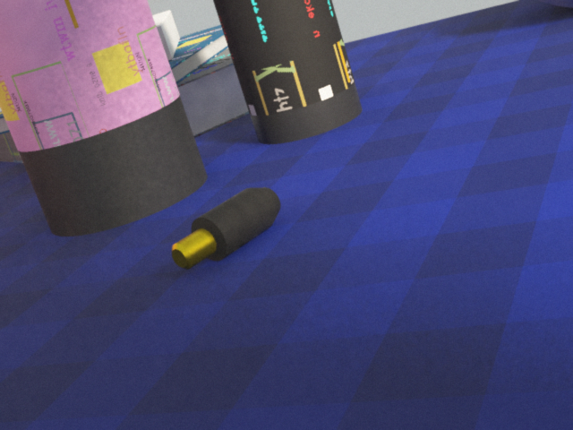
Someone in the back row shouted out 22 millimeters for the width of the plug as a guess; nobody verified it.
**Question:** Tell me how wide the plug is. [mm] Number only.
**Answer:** 15

